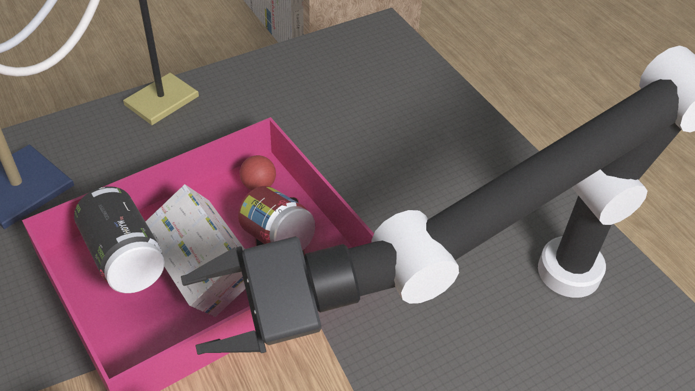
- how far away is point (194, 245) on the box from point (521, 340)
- ~46.5cm
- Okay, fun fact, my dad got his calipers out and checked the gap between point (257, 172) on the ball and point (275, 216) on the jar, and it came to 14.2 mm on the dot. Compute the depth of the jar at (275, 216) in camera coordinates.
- ~105.5cm
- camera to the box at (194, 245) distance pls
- ~103.9cm
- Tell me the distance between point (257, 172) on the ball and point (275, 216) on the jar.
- Roughly 14.2cm. The 14.2 mm figure must have the wrong number or unit.
